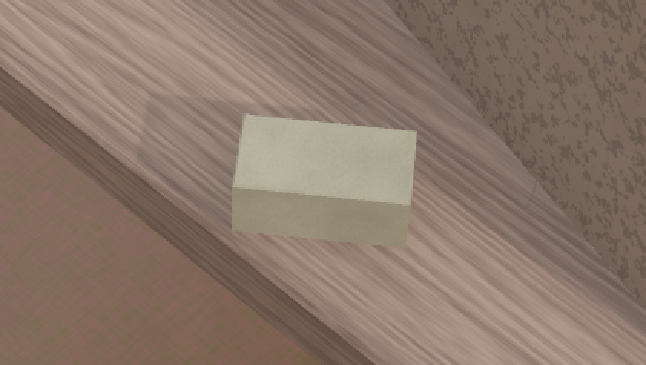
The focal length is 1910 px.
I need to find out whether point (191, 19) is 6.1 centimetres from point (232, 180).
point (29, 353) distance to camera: 130.4 centimetres.
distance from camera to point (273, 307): 63.2 centimetres.
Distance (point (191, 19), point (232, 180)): 7.5 centimetres.
